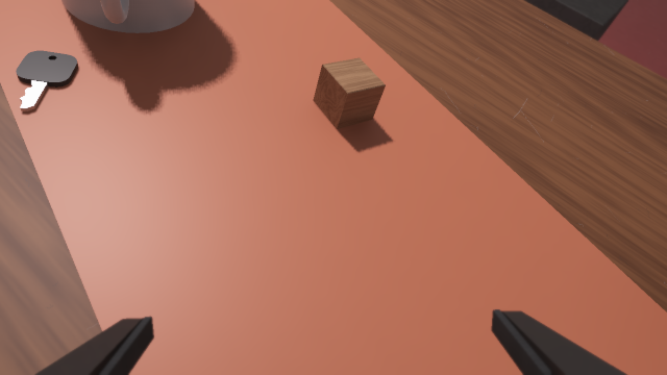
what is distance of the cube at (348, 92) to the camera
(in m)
Approx. 0.252 m
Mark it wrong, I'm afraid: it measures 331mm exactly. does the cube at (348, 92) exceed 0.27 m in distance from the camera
Yes
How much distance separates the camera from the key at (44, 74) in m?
Approx. 0.317 m
